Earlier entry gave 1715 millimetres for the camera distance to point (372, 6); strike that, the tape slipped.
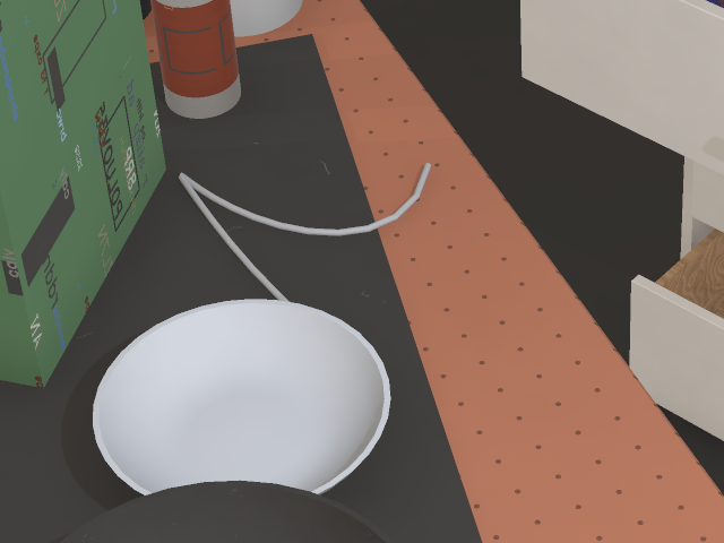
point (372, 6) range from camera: 2907 millimetres
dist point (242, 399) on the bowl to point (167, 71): 236 millimetres
